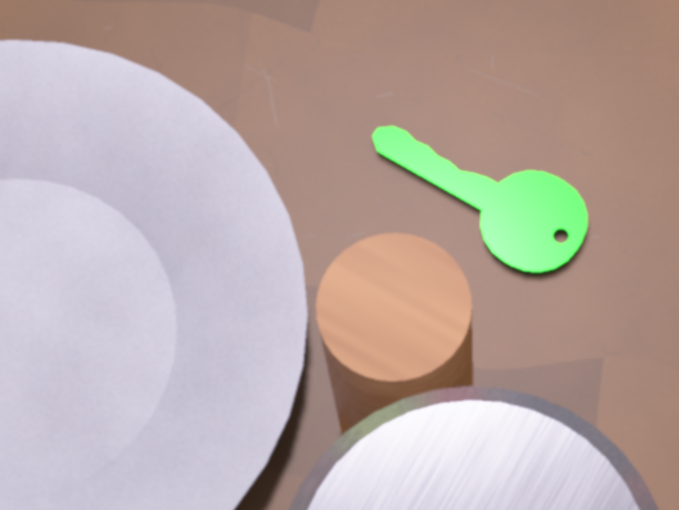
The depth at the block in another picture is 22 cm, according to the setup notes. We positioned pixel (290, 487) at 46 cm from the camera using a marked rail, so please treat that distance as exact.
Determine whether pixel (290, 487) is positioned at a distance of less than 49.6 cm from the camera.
Yep
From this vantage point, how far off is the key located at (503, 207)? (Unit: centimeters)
47.2
